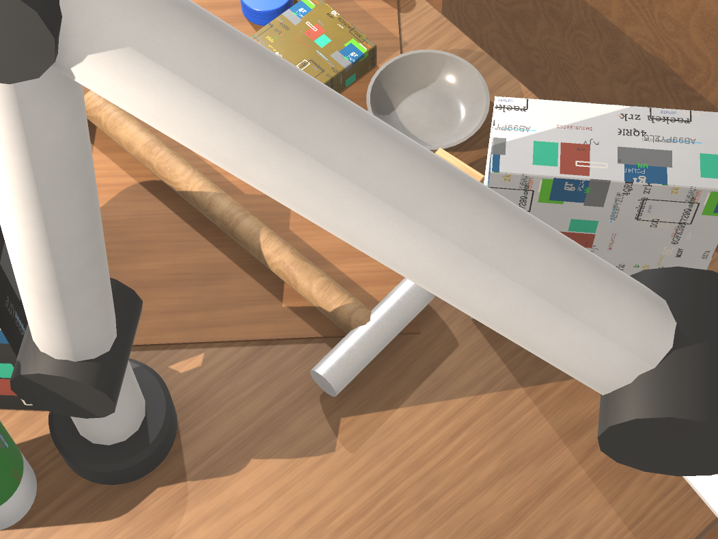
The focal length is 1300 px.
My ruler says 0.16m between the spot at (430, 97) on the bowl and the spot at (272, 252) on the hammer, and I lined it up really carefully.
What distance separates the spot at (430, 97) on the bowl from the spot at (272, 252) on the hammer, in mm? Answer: 160 mm
